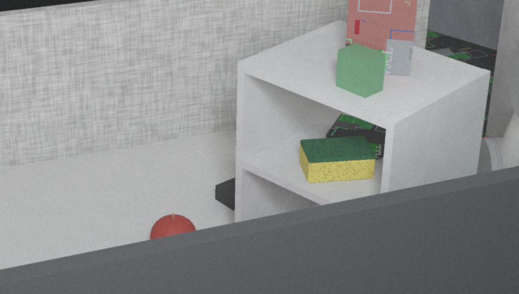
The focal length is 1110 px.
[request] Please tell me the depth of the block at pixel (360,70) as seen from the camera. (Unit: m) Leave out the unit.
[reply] 1.49
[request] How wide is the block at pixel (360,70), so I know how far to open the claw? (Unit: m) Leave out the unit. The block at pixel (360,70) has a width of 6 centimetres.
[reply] 0.06
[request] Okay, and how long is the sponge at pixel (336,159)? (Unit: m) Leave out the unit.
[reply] 0.11
